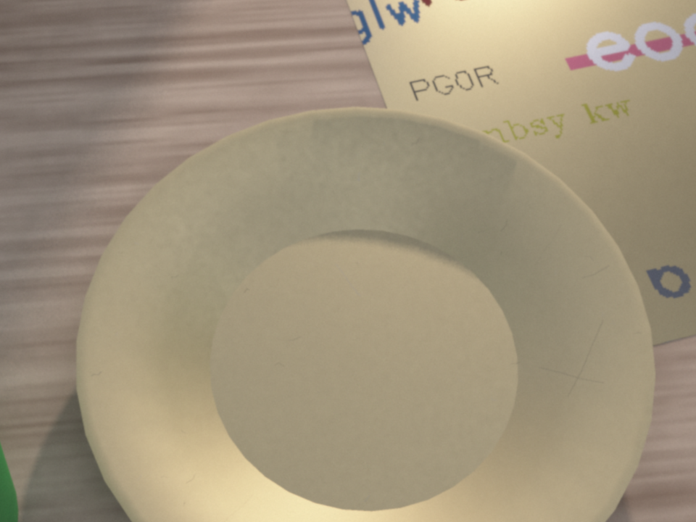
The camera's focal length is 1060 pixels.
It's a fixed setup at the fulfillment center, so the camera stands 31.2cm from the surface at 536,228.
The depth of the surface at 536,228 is 31.2cm.
